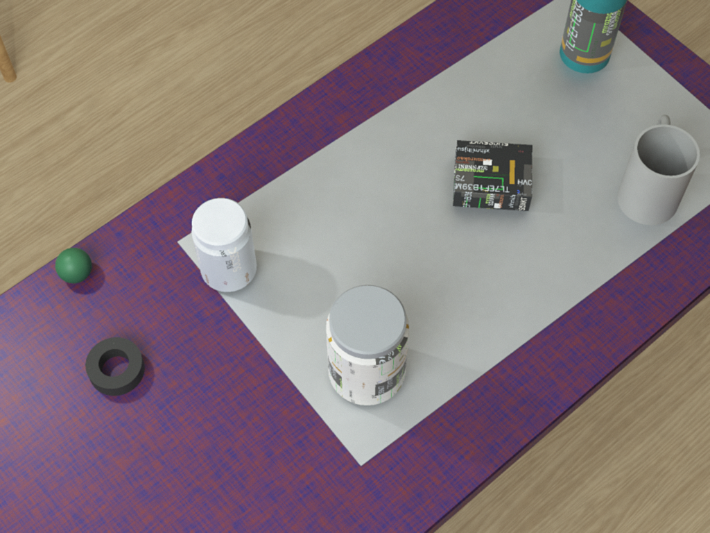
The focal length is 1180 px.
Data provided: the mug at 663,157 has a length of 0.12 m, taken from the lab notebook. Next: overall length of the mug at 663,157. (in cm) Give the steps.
Physical size: about 12.0 cm (given)
No estimate is needed, so the answer is 12.0 cm.
